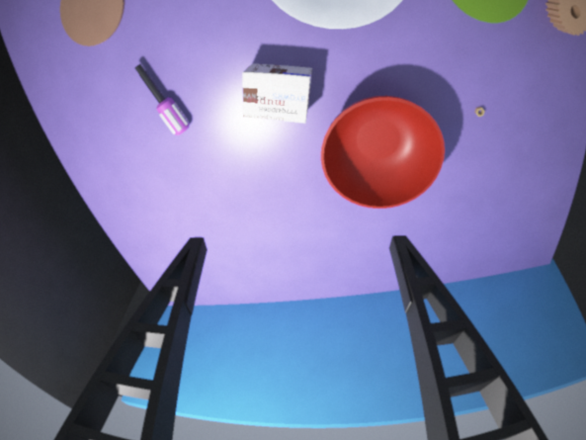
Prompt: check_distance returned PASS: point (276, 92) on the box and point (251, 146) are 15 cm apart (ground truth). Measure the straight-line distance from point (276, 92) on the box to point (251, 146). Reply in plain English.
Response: 15 cm

